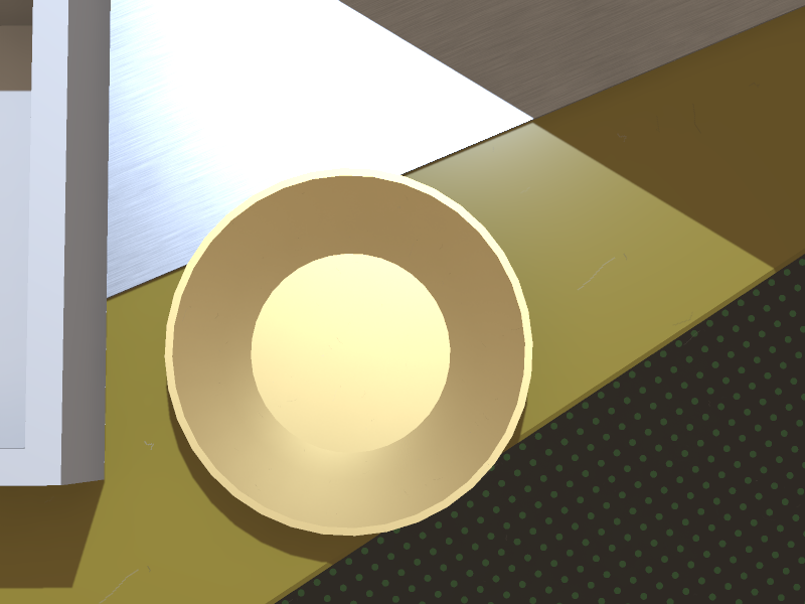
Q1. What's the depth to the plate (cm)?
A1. 60.6 centimeters

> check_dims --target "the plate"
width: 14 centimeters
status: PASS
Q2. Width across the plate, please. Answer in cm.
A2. 14 centimeters

